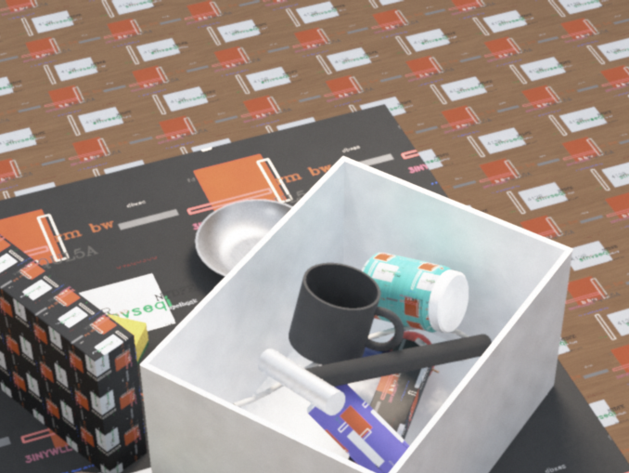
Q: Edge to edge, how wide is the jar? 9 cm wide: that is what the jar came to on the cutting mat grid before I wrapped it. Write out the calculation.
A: Physical size: about 9.0 cm (from the question)
So the width is 9.0 cm.
